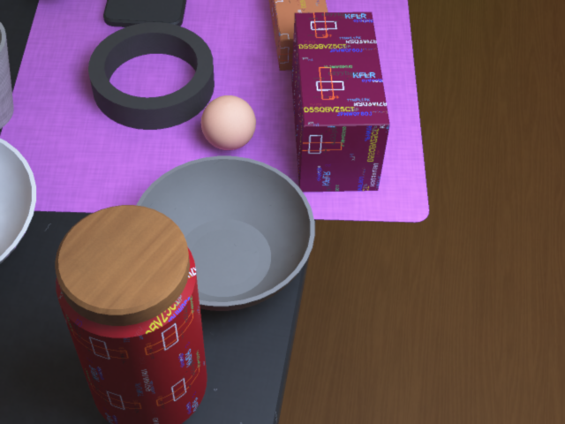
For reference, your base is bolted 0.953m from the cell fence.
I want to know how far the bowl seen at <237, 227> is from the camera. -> 0.637m
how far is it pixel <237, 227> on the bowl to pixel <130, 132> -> 0.131m
